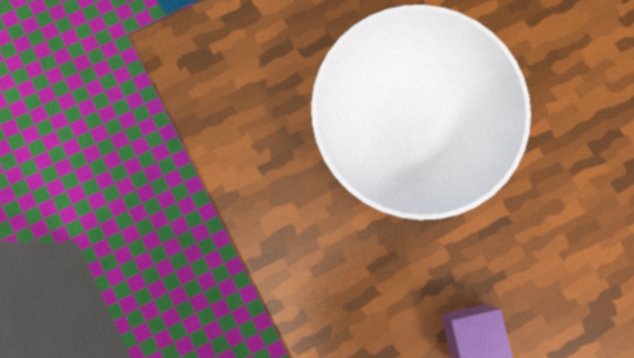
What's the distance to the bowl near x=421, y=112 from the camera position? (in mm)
About 420mm.
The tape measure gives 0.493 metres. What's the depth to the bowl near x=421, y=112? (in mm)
493mm.
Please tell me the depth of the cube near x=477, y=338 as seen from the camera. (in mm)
About 432mm.
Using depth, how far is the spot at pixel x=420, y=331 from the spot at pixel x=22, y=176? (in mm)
About 1103mm.
